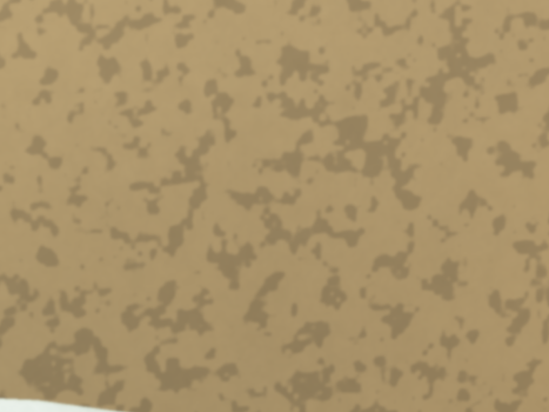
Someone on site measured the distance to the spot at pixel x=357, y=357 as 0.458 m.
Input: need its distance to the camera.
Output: The camera is 0.458 m from the spot at pixel x=357, y=357.
